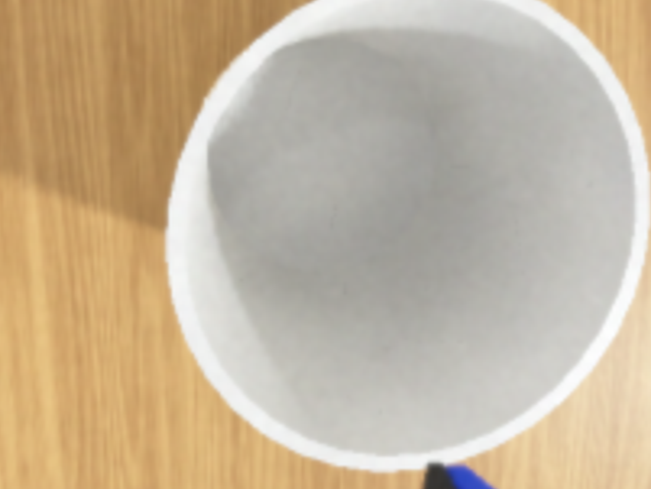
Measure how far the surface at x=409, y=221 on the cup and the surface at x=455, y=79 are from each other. 4.3 centimetres
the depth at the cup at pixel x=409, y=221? 26.6 centimetres
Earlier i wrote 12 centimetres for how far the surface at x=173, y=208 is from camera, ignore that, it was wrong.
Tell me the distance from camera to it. 17.4 centimetres
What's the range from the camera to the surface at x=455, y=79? 23.7 centimetres
